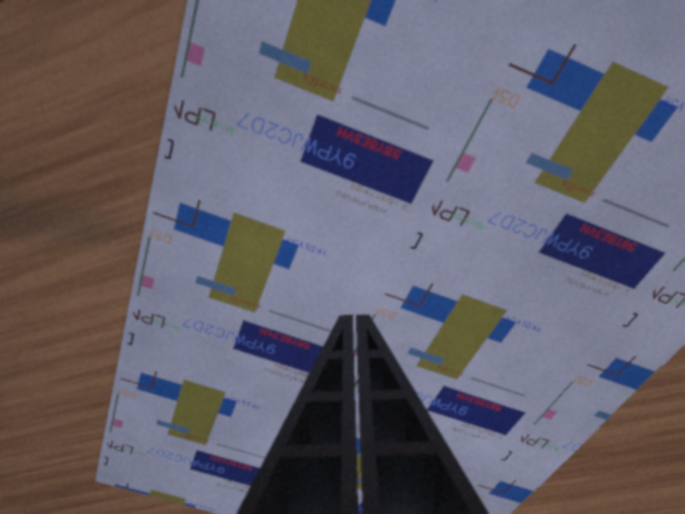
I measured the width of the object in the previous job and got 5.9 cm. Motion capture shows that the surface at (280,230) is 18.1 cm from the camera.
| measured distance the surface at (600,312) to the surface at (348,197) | 10.7 cm |
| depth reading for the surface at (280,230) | 18.1 cm |
